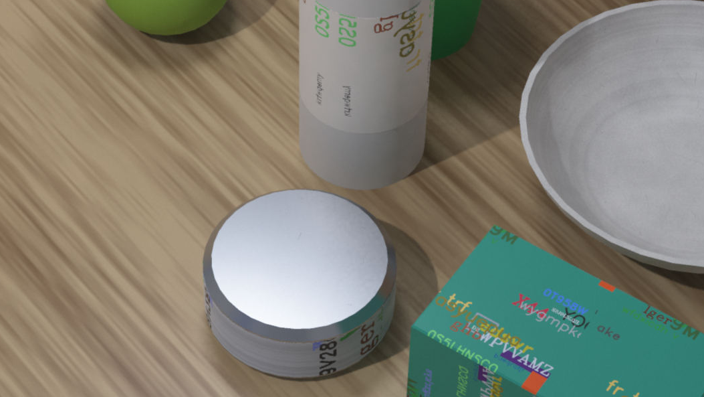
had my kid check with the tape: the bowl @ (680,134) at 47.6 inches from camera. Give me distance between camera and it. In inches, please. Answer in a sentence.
The depth of the bowl @ (680,134) is 47.6 inches.
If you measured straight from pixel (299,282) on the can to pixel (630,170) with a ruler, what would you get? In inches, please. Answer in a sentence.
Measured point to point, pixel (299,282) on the can and pixel (630,170) are 8.2 inches apart.
